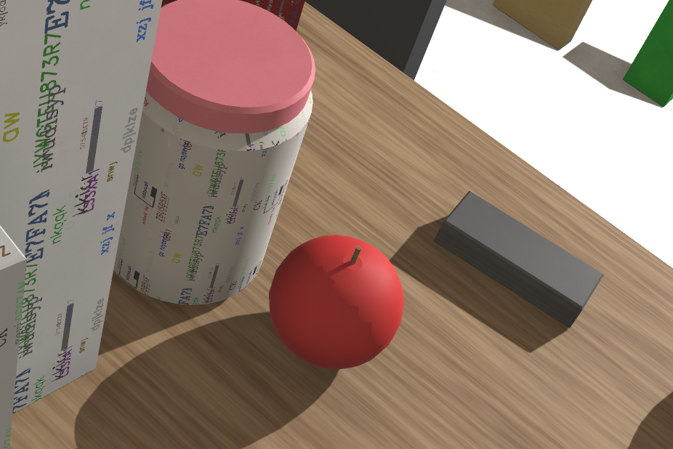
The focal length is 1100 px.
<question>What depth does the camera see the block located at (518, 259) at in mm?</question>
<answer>about 596 millimetres</answer>
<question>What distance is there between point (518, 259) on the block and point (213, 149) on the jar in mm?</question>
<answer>about 211 millimetres</answer>
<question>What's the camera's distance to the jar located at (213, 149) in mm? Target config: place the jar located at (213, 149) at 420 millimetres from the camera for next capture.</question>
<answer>about 457 millimetres</answer>
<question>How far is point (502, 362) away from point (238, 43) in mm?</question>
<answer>about 218 millimetres</answer>
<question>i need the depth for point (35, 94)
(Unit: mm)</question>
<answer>about 342 millimetres</answer>
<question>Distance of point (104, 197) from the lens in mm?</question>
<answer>about 409 millimetres</answer>
